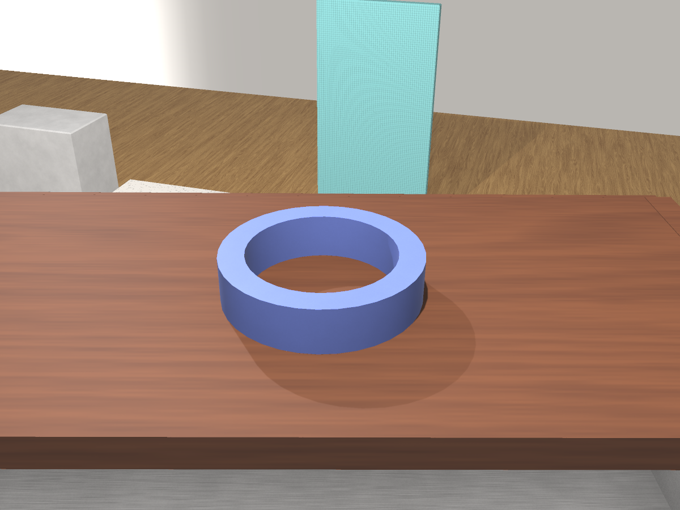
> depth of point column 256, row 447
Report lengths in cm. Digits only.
27
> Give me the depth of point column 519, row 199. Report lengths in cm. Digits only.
45.6
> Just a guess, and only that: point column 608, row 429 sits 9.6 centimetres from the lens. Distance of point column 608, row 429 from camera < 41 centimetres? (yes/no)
Yes.
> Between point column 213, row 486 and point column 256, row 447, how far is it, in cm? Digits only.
14.2
